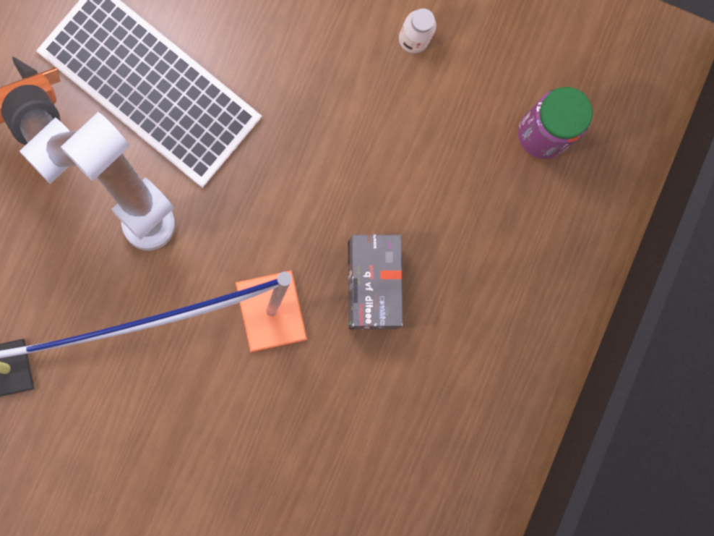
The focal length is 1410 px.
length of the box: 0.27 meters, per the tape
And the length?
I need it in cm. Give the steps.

Physical size = 27.0 cm (given)
There's nothing to calculate: the length is 27.0 cm.
